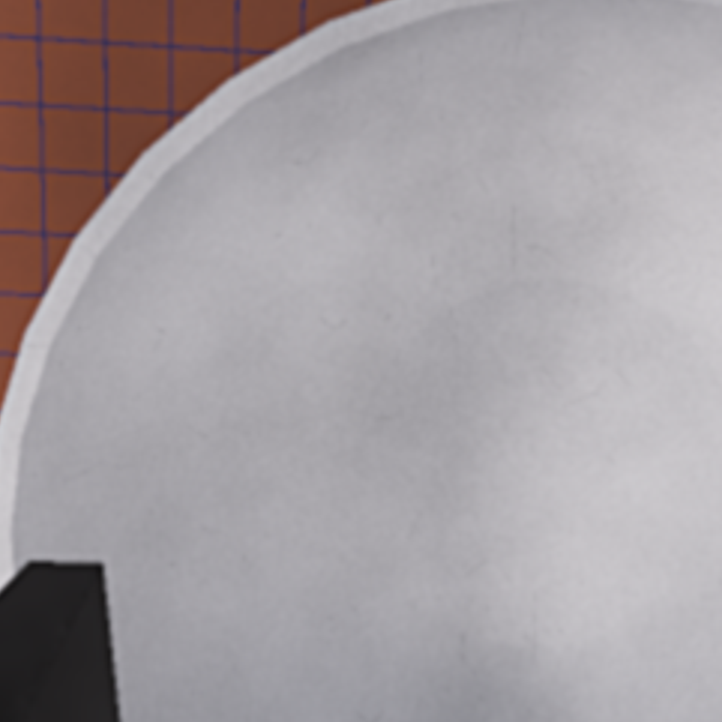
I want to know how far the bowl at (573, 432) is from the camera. 7.9 inches
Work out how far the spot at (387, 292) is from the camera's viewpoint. 7.7 inches
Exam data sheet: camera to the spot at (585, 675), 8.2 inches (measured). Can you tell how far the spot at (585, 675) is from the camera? 8.2 inches
